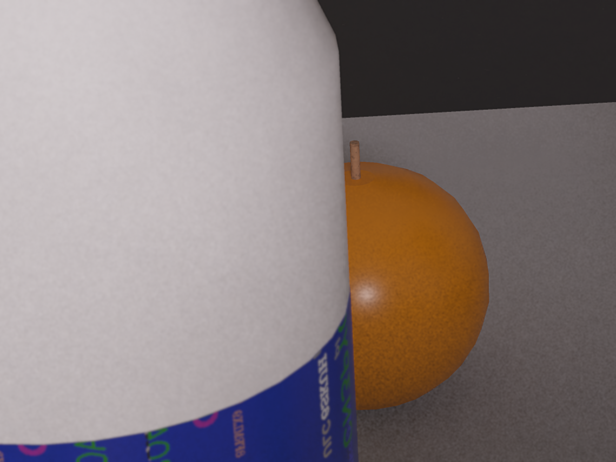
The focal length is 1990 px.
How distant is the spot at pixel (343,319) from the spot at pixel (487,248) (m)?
0.353 metres
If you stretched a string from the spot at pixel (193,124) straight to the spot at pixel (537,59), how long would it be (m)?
2.457 metres
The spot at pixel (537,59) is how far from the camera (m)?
2.664 metres
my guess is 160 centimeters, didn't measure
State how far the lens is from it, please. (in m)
2.664 metres
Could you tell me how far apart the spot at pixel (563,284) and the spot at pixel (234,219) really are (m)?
0.365 metres
